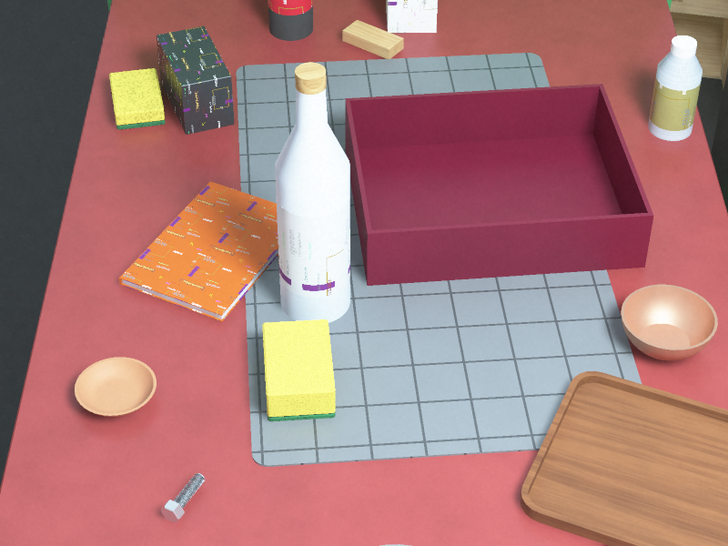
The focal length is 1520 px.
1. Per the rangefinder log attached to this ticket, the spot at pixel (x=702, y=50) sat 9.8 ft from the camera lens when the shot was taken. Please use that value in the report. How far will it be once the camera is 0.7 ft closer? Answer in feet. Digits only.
9.1
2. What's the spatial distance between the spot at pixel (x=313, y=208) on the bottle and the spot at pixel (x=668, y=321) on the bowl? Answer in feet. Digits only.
1.2
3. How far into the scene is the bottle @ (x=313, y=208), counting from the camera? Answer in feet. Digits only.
4.6
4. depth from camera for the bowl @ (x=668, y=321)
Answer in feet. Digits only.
4.9
